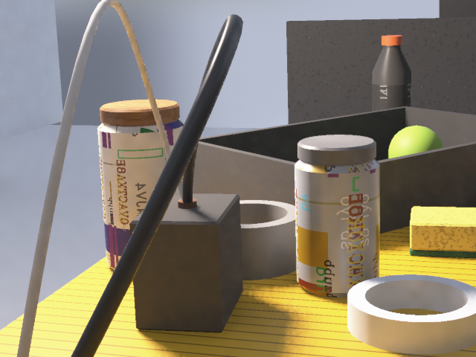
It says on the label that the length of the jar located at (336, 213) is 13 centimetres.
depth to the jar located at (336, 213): 67.9 centimetres
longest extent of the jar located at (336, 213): 13 centimetres
